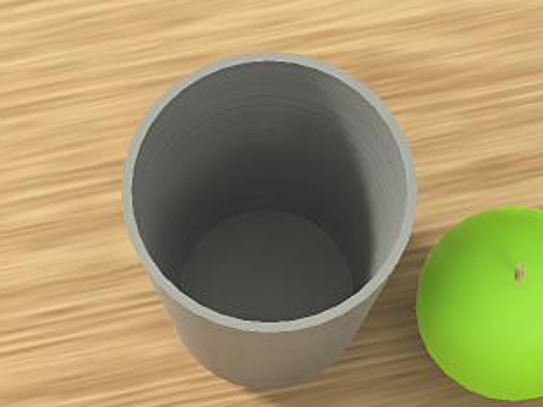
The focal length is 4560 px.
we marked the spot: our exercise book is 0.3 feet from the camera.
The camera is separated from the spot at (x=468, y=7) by 4.9 feet.
